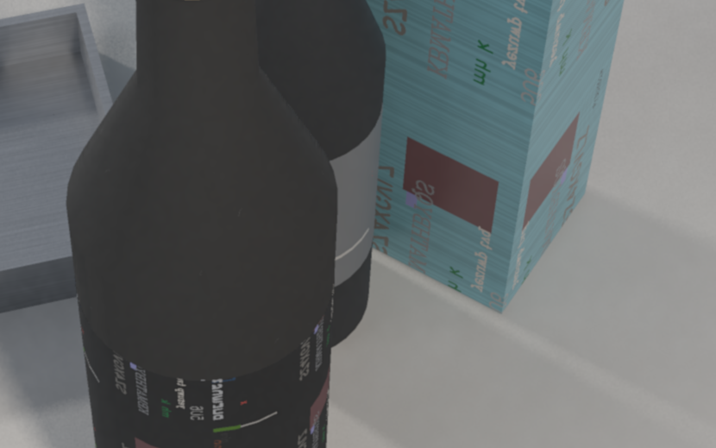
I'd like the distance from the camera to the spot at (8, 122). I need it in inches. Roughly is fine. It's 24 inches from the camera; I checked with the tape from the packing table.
Based on your figure, 24 inches.
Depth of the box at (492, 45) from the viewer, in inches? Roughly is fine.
That's 20 inches.
